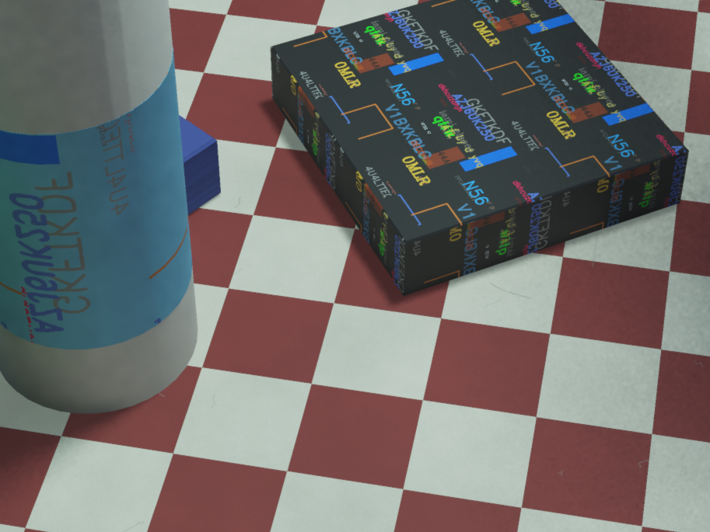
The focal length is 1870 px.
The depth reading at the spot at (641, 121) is 85.5 centimetres.
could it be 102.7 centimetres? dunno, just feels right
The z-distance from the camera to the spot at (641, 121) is 85.5 centimetres.
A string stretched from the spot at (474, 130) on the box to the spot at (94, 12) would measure 25.9 centimetres.
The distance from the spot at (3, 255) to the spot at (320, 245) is 17.5 centimetres.
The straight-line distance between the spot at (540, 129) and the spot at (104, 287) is 23.1 centimetres.
